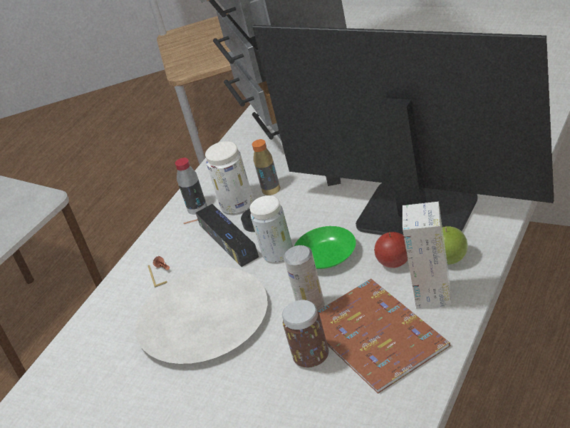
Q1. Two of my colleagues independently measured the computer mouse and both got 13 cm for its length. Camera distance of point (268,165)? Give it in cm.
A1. 205 cm.

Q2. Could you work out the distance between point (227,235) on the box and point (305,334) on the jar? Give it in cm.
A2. 41 cm.

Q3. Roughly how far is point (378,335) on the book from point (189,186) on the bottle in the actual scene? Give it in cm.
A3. 60 cm.

